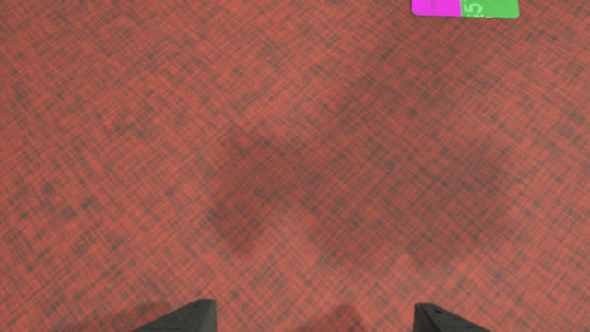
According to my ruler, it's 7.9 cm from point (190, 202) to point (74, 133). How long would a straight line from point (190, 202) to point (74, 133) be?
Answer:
7.9 cm
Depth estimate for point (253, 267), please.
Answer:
~16 cm
